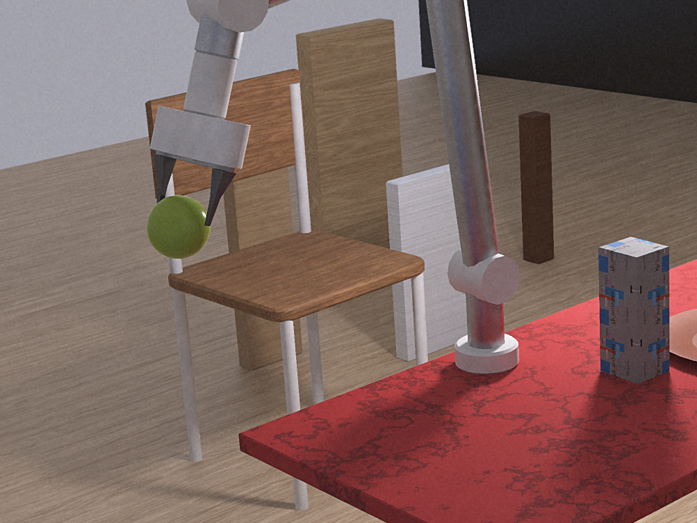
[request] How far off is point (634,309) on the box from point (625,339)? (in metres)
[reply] 0.05 m
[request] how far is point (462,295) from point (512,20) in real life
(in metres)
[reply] 3.67 m
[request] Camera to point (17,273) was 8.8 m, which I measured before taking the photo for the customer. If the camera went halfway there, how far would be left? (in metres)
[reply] 4.4 m
